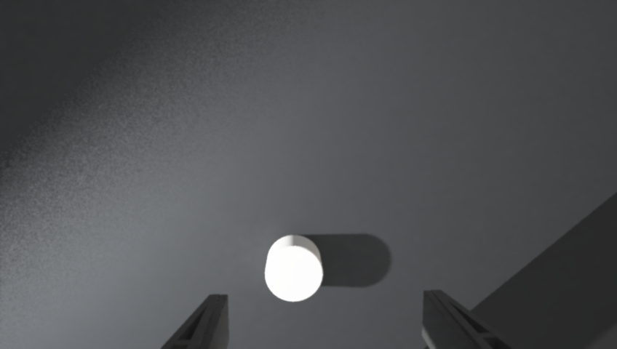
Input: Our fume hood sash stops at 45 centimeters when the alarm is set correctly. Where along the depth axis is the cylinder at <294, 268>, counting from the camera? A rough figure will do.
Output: 40 centimeters
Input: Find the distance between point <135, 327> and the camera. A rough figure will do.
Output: 44 centimeters
